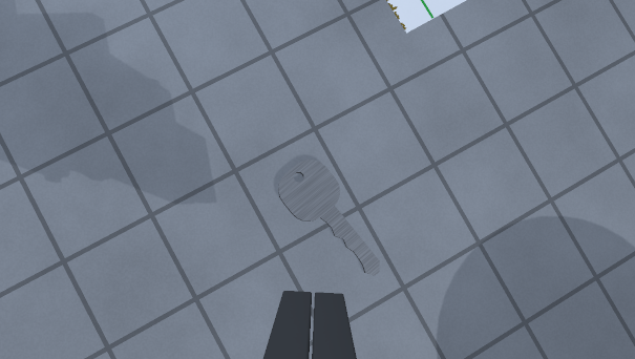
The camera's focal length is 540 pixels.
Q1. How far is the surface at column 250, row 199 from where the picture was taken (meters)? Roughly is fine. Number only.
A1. 0.21

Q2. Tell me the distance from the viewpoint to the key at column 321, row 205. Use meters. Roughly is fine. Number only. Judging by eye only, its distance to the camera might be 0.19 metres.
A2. 0.21

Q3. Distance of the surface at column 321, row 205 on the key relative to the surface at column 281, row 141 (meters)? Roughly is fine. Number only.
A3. 0.03

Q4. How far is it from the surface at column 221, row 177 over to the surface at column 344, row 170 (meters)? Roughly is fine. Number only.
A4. 0.05

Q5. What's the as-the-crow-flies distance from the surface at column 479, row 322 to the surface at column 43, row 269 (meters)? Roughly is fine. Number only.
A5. 0.17

